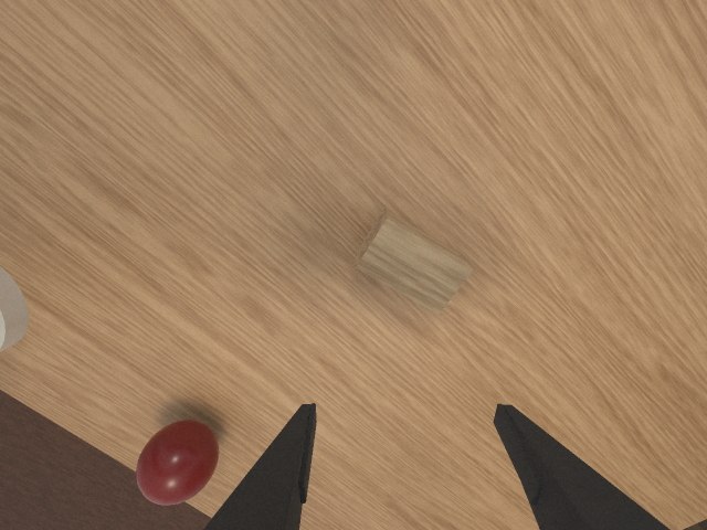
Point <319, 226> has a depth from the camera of 8.2 inches.
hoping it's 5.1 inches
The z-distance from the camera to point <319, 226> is 8.2 inches.
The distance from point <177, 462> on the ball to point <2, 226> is 8 inches.
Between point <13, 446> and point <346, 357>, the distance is 93 inches.
